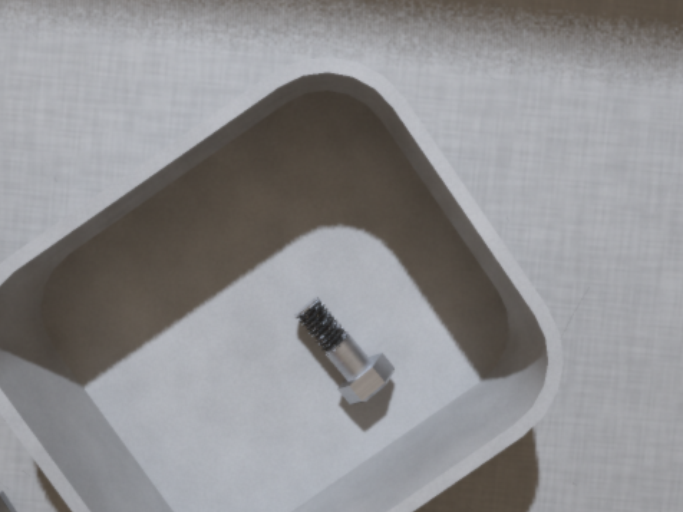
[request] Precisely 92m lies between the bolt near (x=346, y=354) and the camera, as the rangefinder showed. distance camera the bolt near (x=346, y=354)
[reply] I think there's been a mix-up: it looks like 0.336m, not 92m.
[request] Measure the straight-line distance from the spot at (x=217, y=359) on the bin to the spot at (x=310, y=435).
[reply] 0.046m
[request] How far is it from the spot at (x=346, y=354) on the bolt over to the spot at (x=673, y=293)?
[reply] 0.13m
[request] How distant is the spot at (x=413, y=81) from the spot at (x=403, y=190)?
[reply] 0.042m
